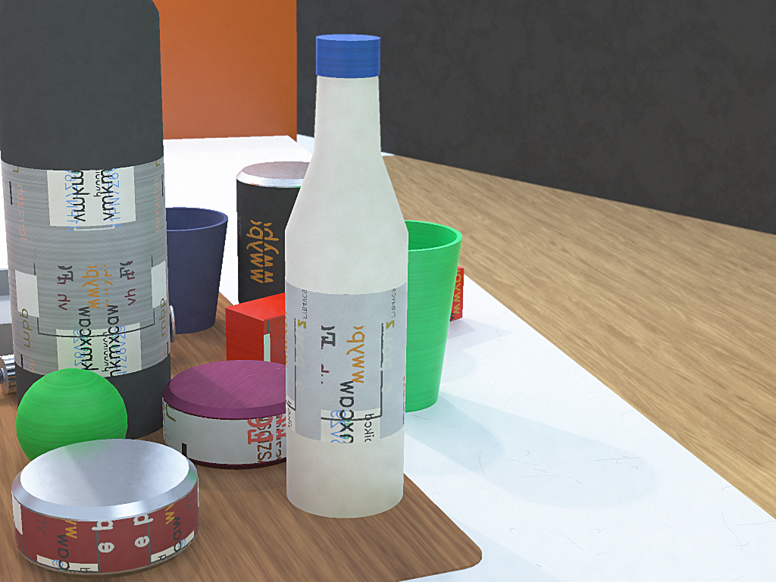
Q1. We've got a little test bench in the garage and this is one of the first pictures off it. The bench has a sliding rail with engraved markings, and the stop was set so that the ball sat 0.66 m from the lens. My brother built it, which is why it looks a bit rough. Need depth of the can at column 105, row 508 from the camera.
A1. 0.578 m

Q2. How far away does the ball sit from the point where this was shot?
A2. 0.66 m

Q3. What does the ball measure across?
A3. 0.053 m

